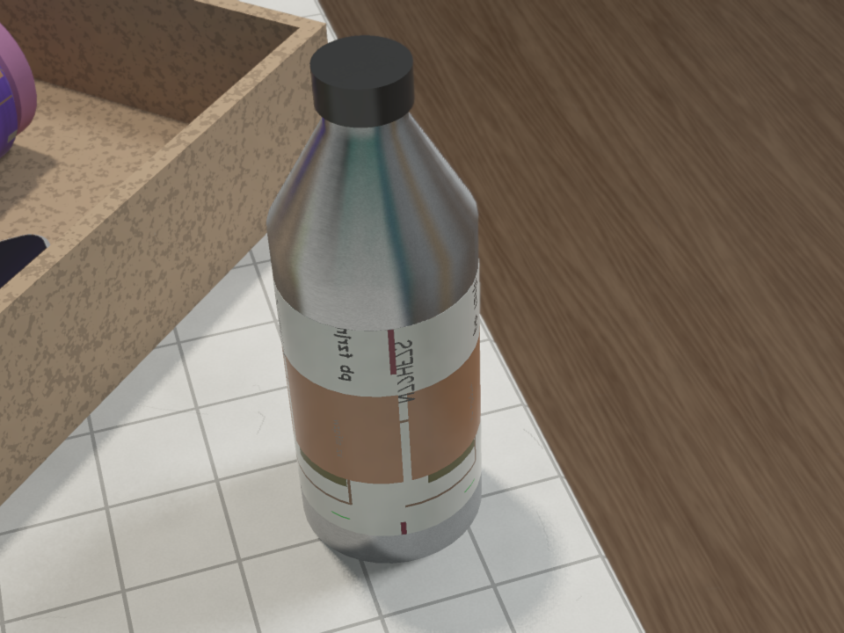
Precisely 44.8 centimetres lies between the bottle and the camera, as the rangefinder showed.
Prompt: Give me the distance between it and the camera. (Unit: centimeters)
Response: 44.8 centimetres.

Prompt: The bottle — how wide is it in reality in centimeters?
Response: 6.4 centimetres.

